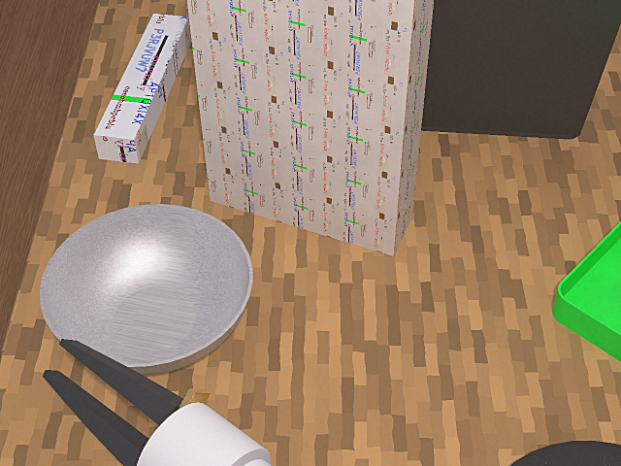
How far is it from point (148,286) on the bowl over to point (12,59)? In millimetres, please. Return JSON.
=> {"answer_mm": 1619}
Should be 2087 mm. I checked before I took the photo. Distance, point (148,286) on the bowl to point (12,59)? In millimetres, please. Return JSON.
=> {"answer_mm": 2087}
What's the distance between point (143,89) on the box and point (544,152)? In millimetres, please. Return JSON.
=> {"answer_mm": 559}
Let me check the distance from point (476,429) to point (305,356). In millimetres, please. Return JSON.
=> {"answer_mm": 207}
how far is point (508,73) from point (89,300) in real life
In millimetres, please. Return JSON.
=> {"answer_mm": 589}
